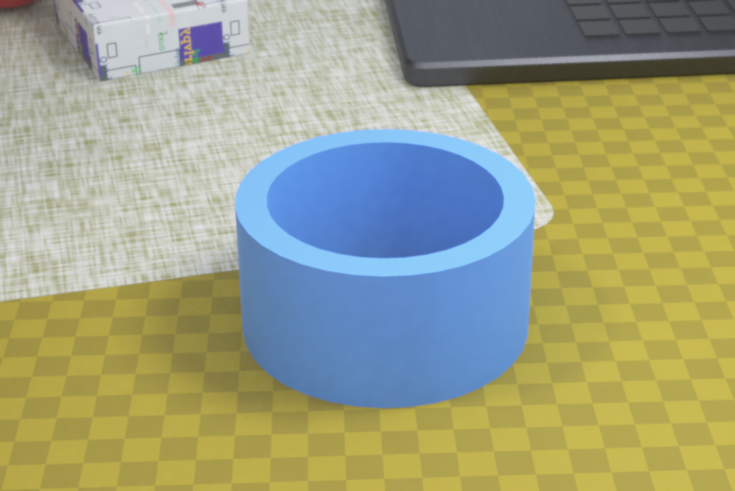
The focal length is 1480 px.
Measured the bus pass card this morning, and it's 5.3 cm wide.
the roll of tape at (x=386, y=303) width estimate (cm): 9.2
